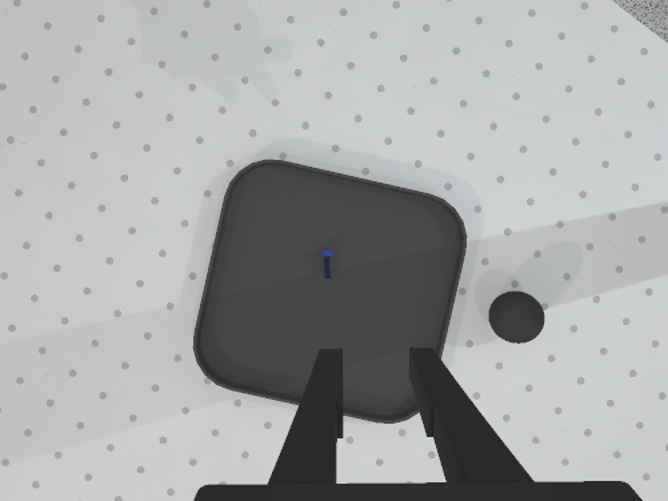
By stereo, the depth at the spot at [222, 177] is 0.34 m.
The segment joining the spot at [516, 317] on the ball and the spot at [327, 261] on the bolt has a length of 0.142 m.
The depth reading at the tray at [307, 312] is 0.339 m.
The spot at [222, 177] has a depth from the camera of 0.34 m.
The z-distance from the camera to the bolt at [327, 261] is 0.331 m.
